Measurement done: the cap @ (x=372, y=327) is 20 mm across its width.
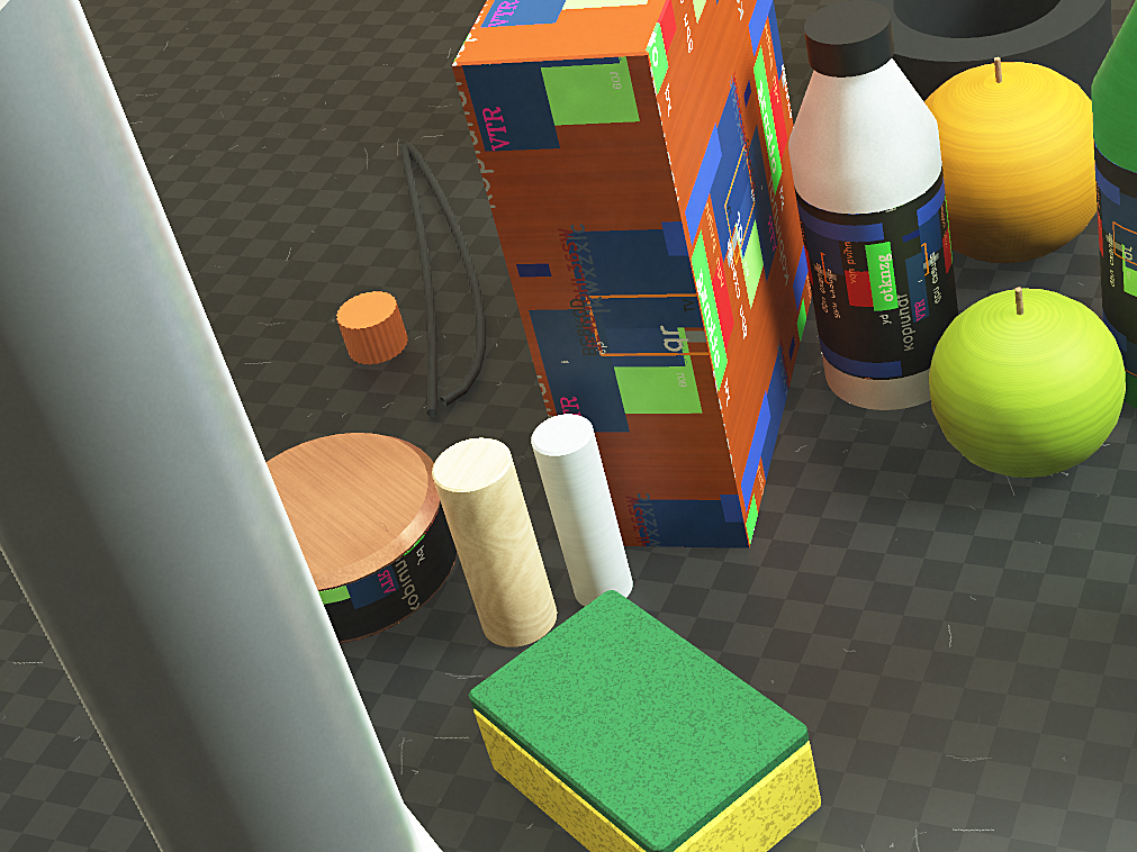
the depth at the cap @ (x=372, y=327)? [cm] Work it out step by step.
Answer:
Physical size = 2.0 cm, as given
Opposite edges: (343, 337), (400, 318)
Size in the image = √((400 − 343)² + (337 − 318)²) = 60 px
Focal length ≈ 2040 px
Depth = focal length × physical size ÷ size in the image = 2040 × 2.0 ÷ 60 = 68.0 cm
